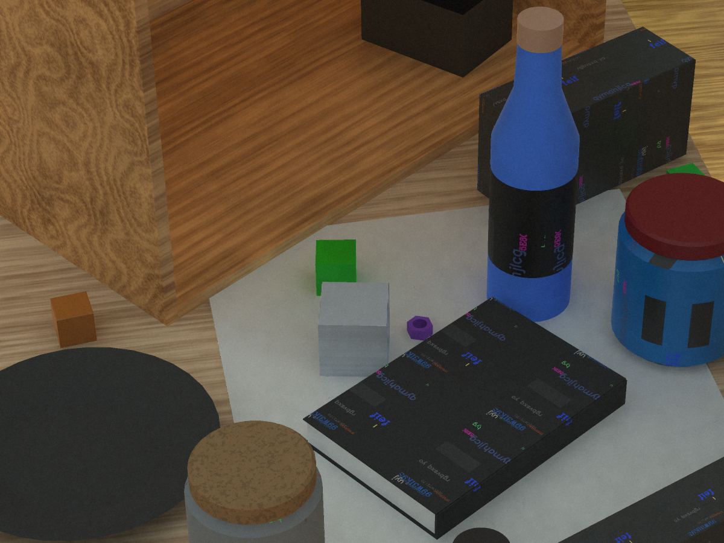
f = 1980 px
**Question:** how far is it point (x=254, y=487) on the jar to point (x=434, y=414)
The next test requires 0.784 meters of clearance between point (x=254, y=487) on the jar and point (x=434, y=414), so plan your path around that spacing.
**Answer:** 0.249 meters

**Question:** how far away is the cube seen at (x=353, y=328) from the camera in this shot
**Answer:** 1.331 meters

